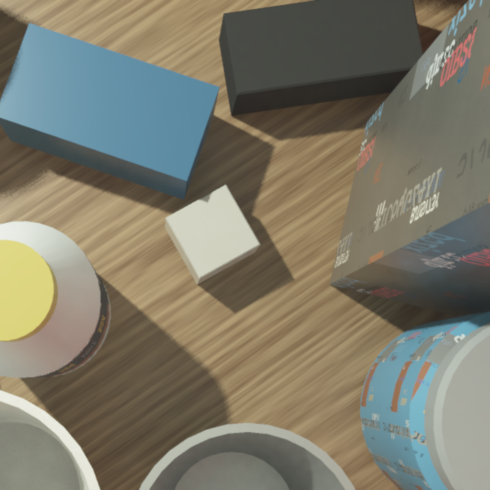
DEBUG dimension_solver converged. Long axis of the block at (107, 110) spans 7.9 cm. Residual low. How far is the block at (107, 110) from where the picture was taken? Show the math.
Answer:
Physical size = 7.9 cm (your figure)
Opposite edges: (9, 77), (203, 144)
Size in pixels = √((203 - 9)² + (144 - 77)²) = 205 px
Focal length ≈ 1000 px
Distance = focal length × physical size / size in pixels = 1000 × 7.9 / 205 = 38.5 cm
